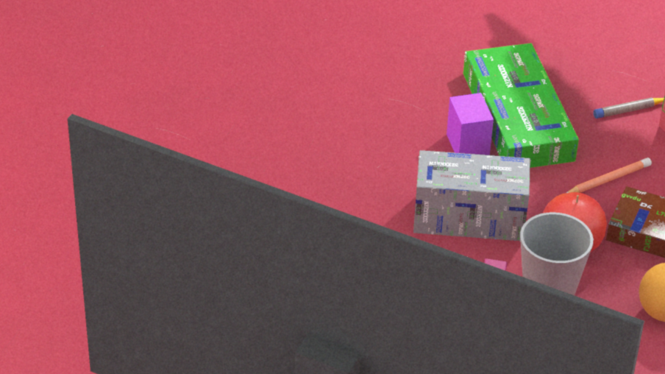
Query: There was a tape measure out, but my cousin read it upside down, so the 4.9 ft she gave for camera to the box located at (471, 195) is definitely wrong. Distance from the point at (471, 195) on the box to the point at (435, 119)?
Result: Somewhere around 0.7 ft.
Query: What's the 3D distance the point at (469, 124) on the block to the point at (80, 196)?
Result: That's roughly 2.2 ft.
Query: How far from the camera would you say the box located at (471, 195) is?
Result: Its depth is about 7.4 ft.
